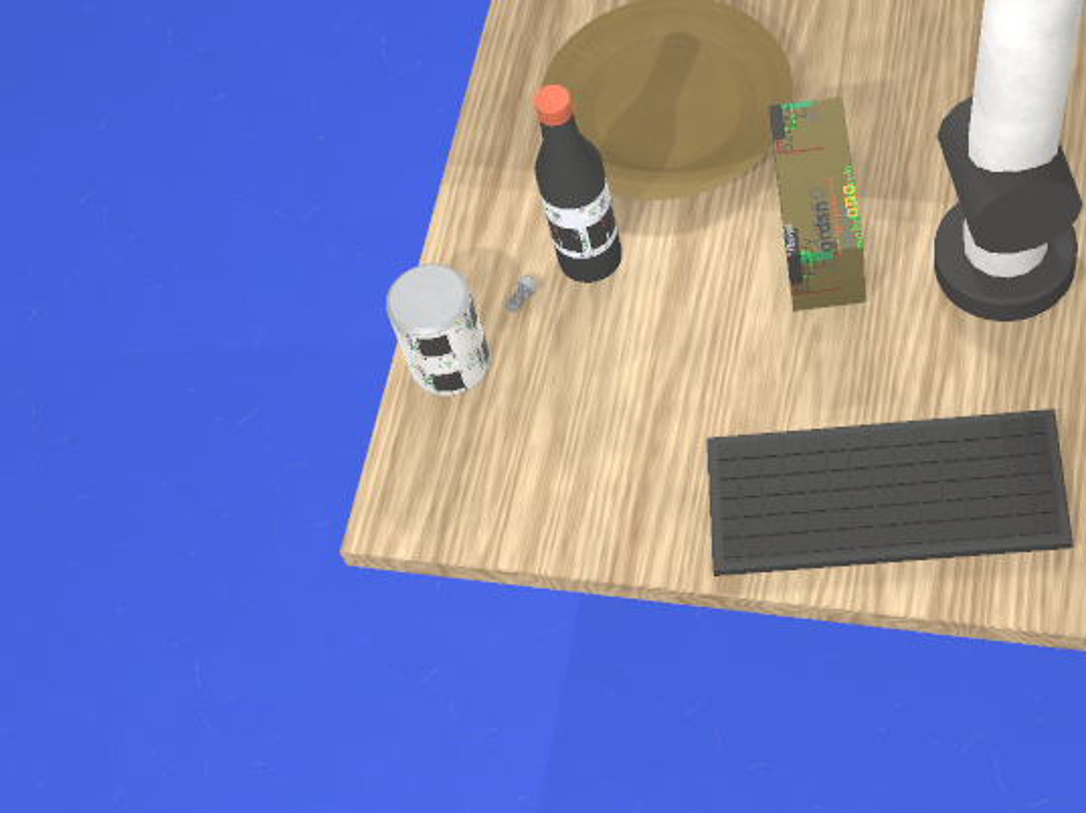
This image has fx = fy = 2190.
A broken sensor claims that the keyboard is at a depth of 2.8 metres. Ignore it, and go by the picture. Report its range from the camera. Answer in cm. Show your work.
Real size ~ 29.9 cm
Endpoints: (710, 506), (1062, 478)
Size in pixels = sqrt((1062 - 710)**2 + (506 - 478)**2) = 353 px
Distance = focal length * real size / size in pixels = 2190 * 29.9 / 353 = 185.5 cm
